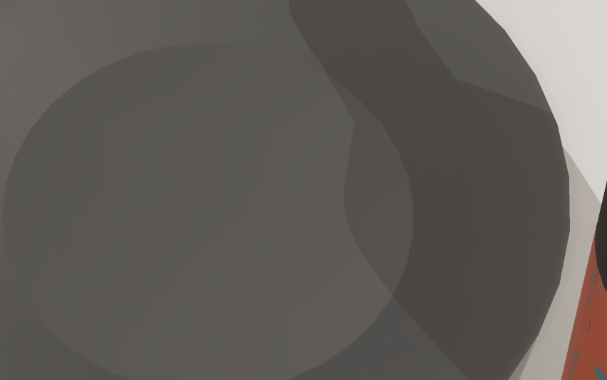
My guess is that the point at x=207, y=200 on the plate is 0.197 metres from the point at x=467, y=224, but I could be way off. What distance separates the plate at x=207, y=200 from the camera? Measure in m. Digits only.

0.965

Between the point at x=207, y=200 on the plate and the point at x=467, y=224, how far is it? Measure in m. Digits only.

0.09

